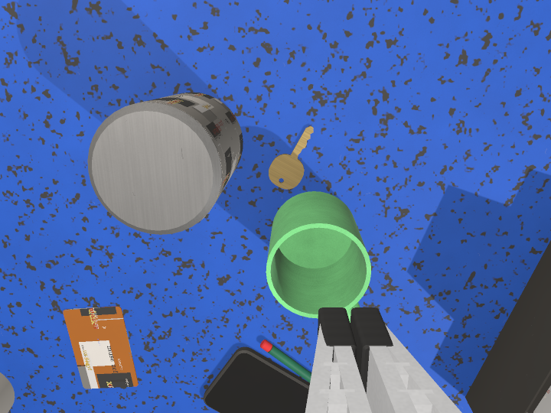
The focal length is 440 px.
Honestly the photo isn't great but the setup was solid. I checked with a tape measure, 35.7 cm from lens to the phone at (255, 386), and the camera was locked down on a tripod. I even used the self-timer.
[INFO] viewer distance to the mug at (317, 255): 32.4 cm.
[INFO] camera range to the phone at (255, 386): 35.7 cm.
